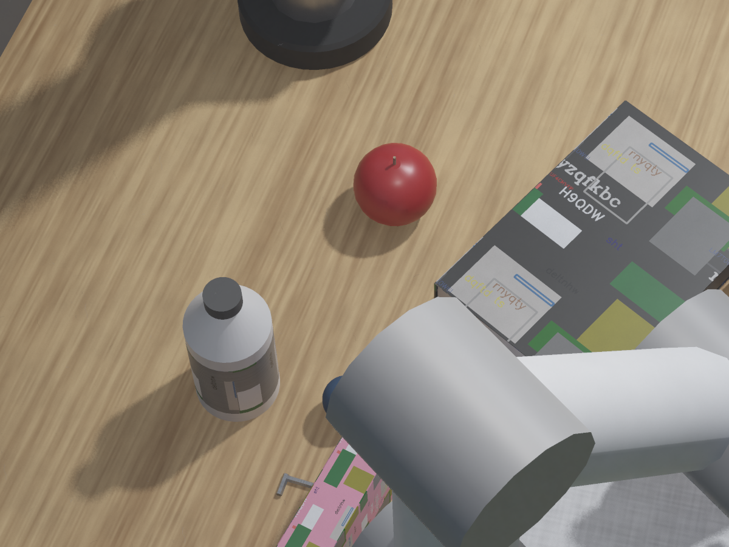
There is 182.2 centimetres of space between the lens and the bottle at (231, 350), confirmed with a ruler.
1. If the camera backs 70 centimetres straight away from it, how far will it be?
252.2 centimetres
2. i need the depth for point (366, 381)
132.9 centimetres
